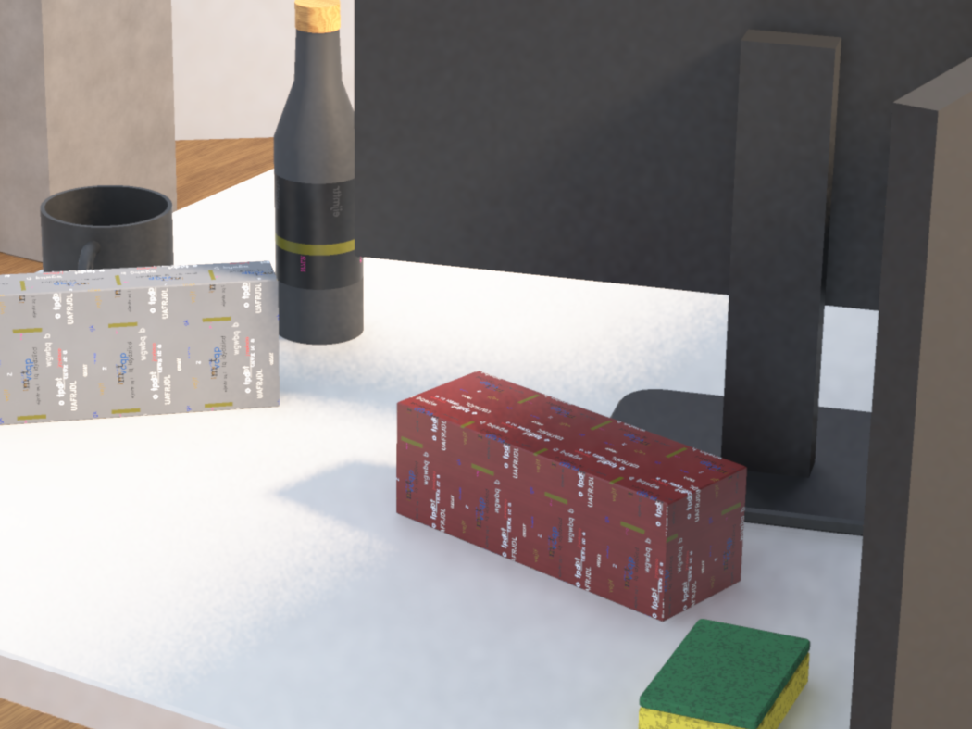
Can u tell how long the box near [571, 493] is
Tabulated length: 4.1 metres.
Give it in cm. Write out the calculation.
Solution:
4.1 metres can't be right, so I'll go by the picture.
Depth: about 166.6 cm
Opposite edges: (396, 433), (741, 557)
Apparent span = sqrt((741 - 396)^2 + (557 - 433)^2) = 367 px
Focal length: about 2900 px
Real span = depth * apparent span / focal length = 166.6 * 367 / 2900 = 21.1 cm
